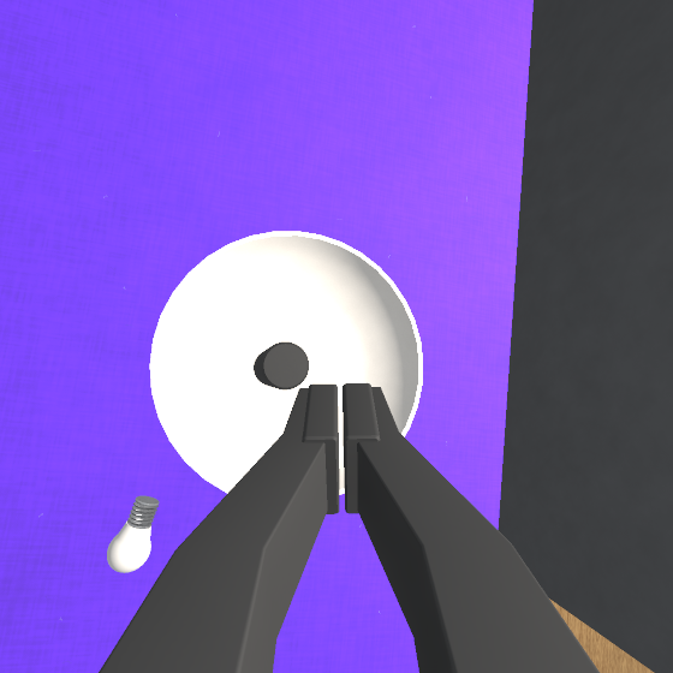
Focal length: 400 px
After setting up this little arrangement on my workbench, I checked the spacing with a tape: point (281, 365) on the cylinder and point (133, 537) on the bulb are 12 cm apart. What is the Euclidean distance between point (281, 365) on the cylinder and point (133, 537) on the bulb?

12 cm

